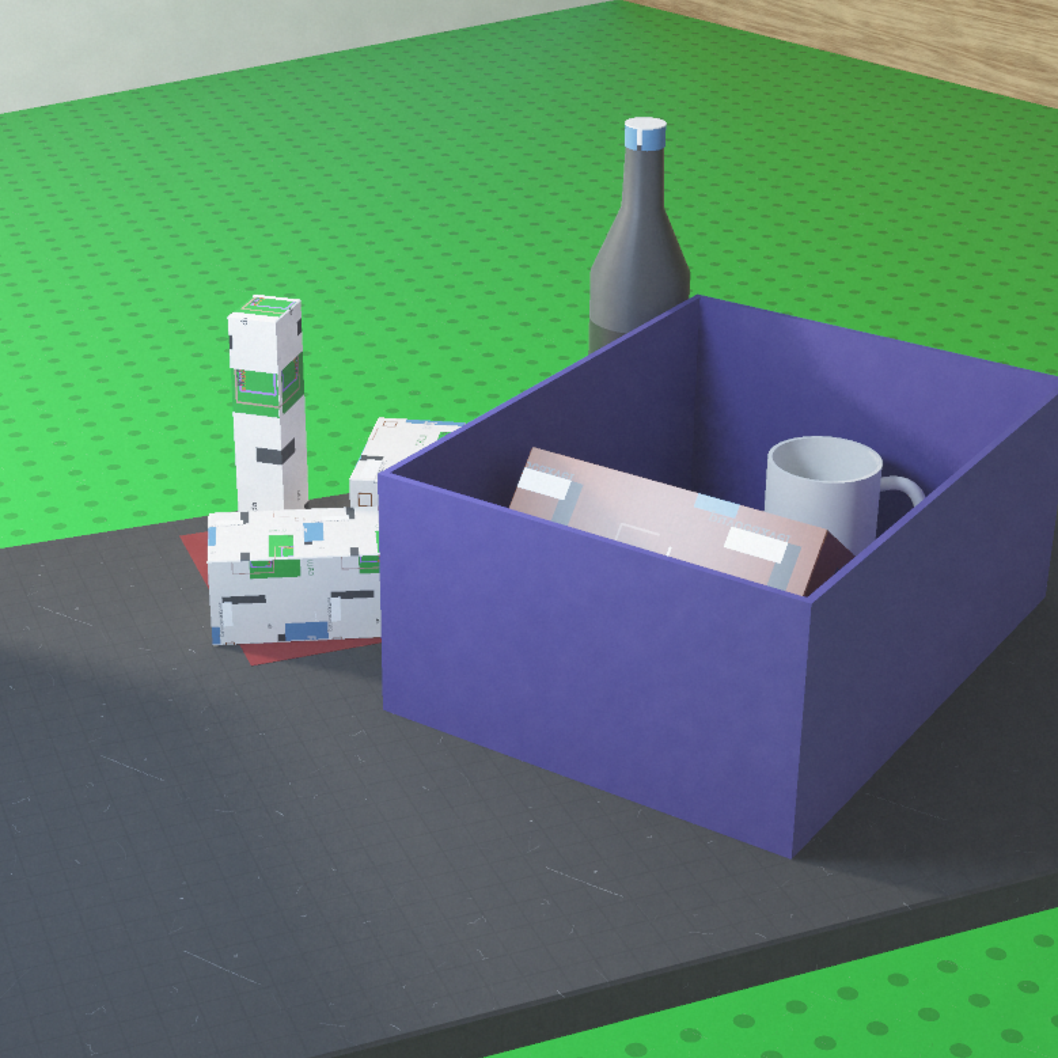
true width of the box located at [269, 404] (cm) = 5
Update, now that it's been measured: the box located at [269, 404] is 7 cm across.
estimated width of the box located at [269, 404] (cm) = 7
